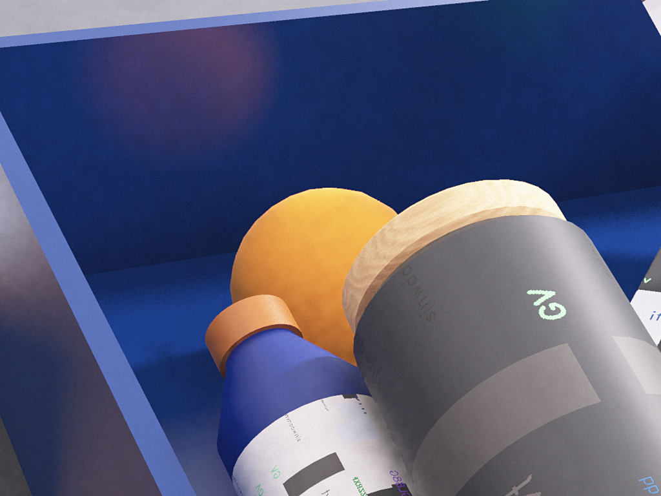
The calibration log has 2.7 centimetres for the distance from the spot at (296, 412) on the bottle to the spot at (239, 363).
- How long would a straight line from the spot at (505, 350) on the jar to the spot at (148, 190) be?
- 23 centimetres.
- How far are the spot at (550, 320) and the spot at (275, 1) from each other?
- 169 centimetres.
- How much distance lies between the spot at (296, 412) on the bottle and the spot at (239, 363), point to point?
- 2.7 centimetres.
